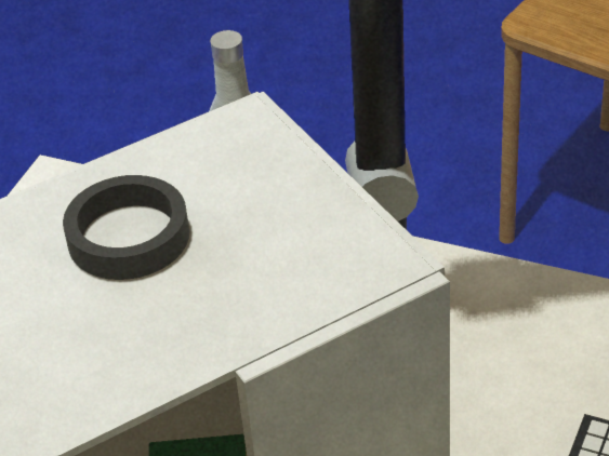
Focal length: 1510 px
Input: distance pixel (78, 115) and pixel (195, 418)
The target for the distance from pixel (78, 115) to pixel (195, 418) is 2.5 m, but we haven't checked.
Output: Around 1.698 m
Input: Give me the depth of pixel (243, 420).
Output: Around 1.133 m
